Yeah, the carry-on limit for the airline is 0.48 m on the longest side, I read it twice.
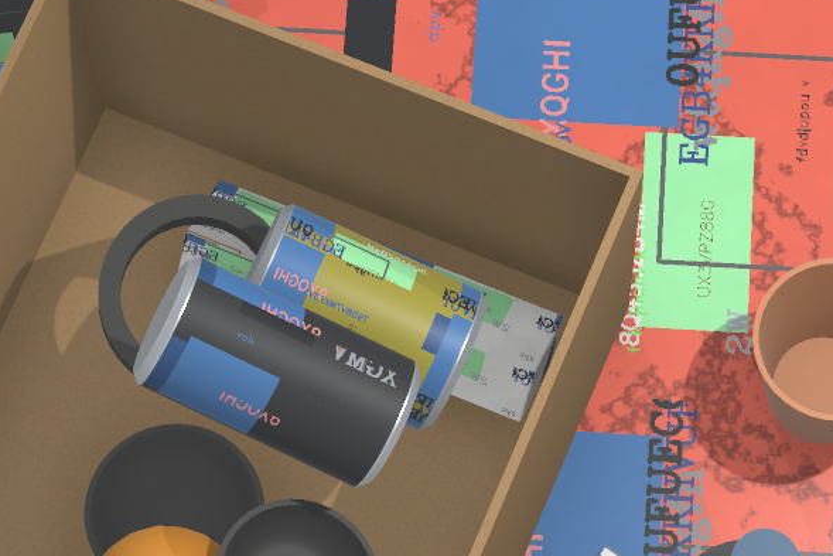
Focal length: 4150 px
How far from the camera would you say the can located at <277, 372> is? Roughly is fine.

1.9 m.

